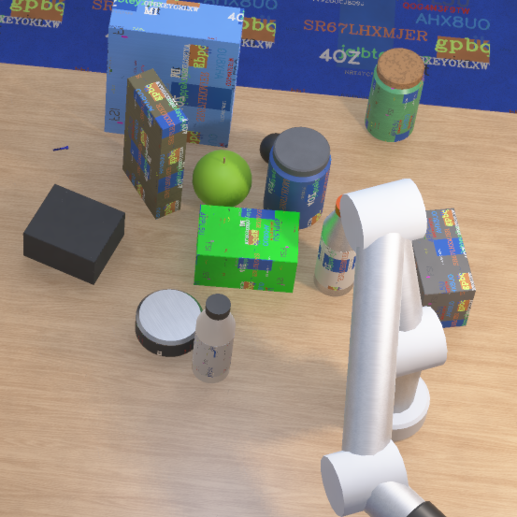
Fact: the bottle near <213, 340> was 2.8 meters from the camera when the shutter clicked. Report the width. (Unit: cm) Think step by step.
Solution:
Distance ~ 280.0 cm (your figure)
Opposite edges: (194, 336), (233, 340)
Size in pixels = sqrt((233 - 194)**2 + (340 - 336)**2) = 39 px
Focal length ~ 2310 px
Physical size = distance * size in pixels / focal length = 280.0 * 39 / 2310 = 4.7 cm
